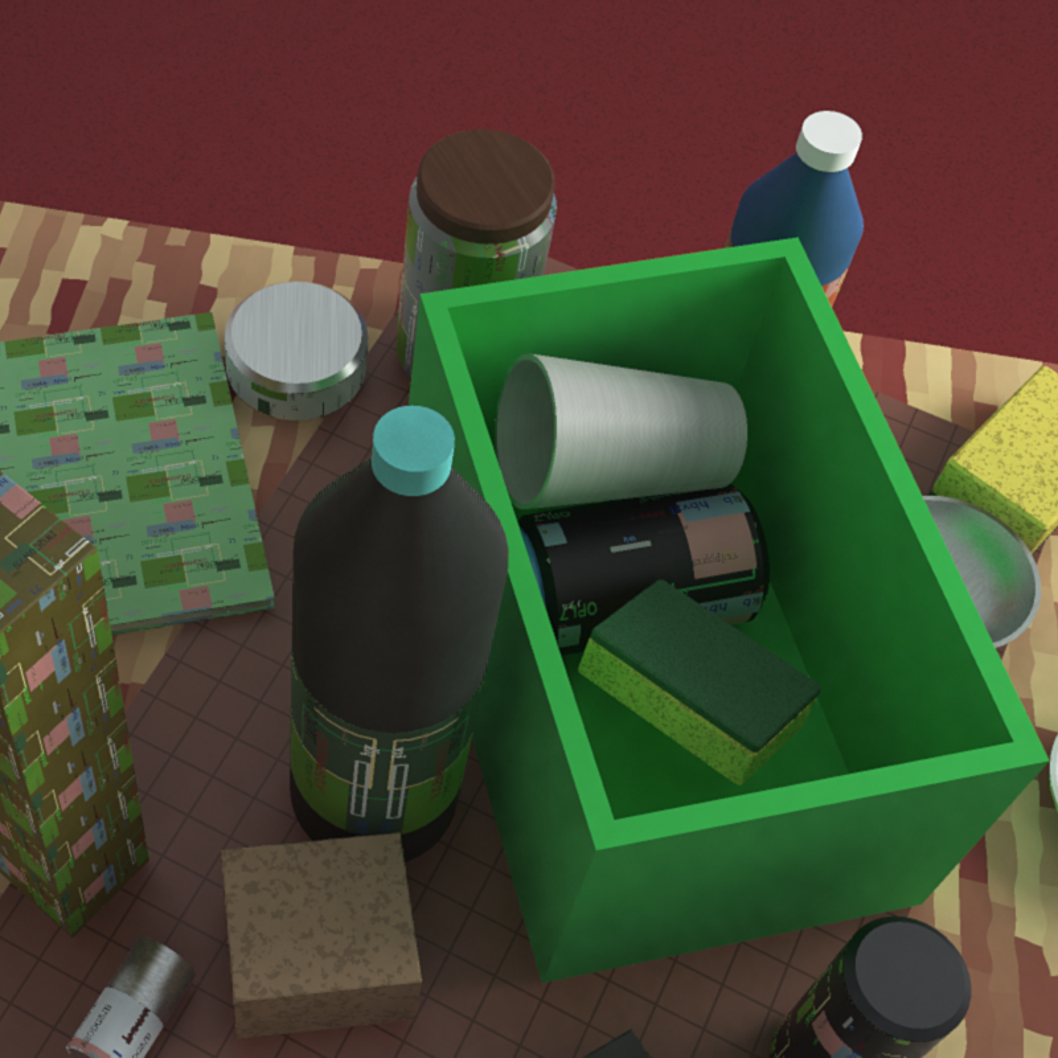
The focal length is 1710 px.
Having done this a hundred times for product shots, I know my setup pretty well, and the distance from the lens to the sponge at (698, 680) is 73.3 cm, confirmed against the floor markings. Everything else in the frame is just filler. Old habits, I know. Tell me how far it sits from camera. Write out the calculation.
Distance = 73.3 cm (as stated)
Answer: 73.3 cm
